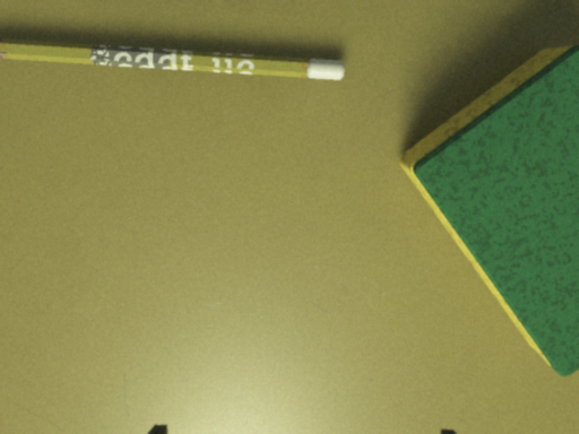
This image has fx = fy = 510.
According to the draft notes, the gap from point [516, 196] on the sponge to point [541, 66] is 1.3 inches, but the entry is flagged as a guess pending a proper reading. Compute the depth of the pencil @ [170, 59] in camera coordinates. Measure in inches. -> 7.4 inches.
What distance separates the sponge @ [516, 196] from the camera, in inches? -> 7.3 inches.
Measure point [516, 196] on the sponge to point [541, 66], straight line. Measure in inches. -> 1.9 inches.
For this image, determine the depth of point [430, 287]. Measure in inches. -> 8.8 inches.
